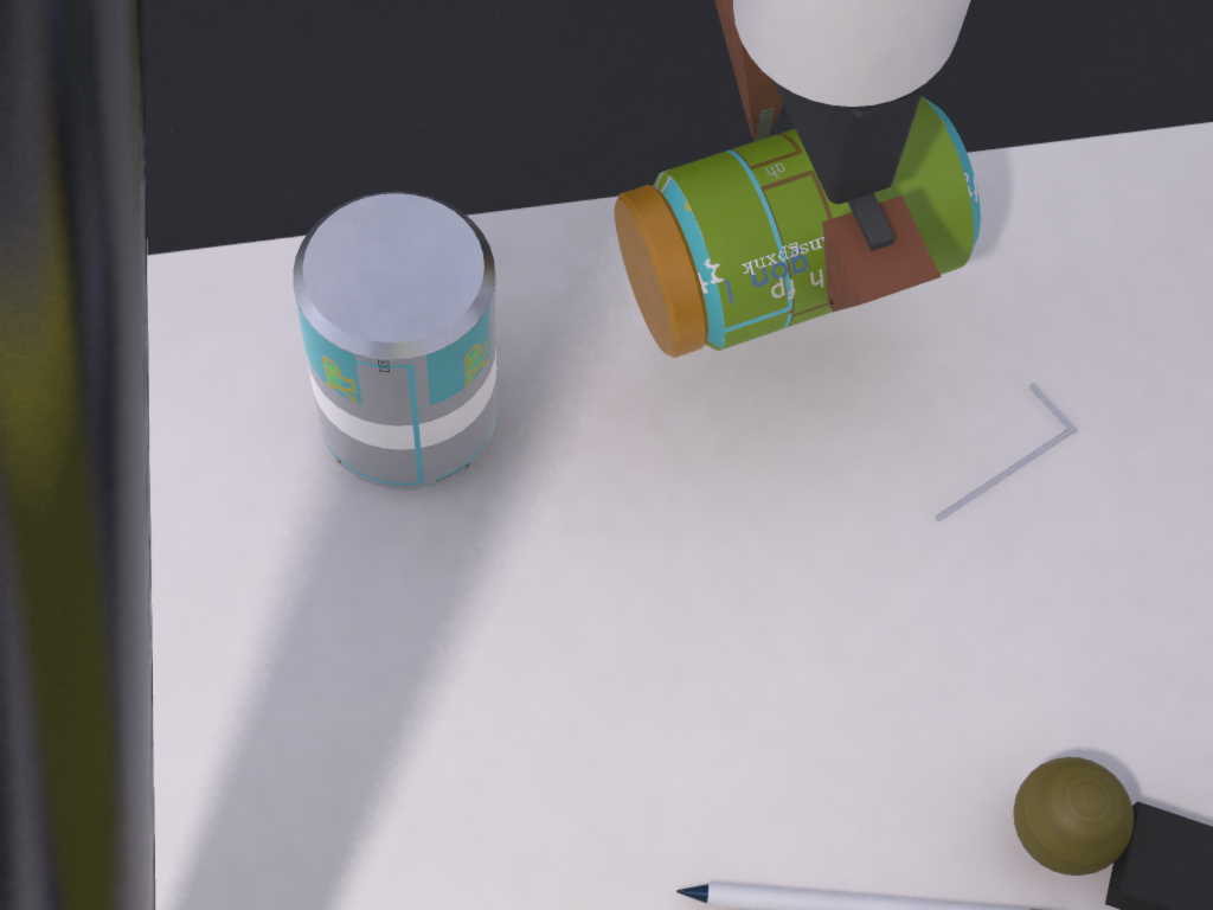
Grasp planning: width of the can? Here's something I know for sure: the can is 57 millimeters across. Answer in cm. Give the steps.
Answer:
Physical size ≈ 5.7 cm (your figure)
Answer: 5.7 cm
